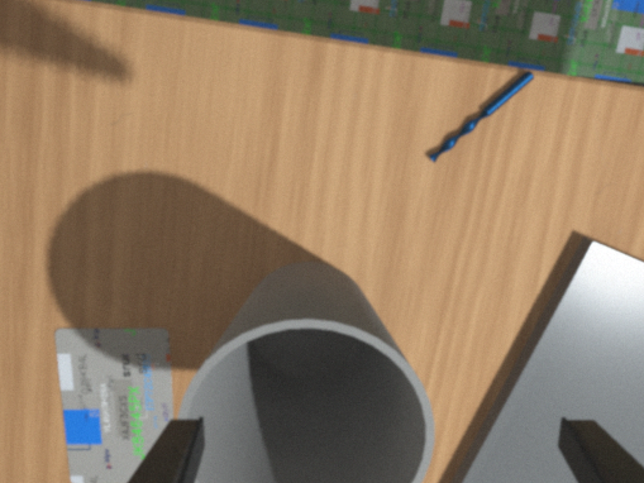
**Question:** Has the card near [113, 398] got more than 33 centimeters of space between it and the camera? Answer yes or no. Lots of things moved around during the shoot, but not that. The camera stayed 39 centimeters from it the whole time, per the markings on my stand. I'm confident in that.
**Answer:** Yes.

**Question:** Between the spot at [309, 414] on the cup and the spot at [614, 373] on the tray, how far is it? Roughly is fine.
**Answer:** About 18 centimeters.

